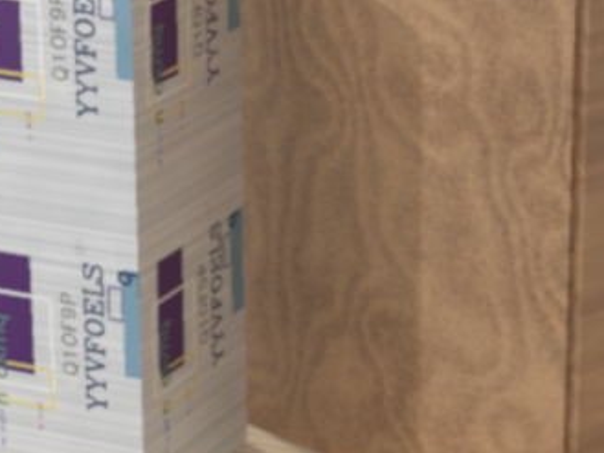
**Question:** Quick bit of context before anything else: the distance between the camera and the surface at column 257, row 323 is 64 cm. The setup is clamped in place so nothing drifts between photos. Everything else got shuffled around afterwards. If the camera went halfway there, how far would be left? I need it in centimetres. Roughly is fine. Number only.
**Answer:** 32

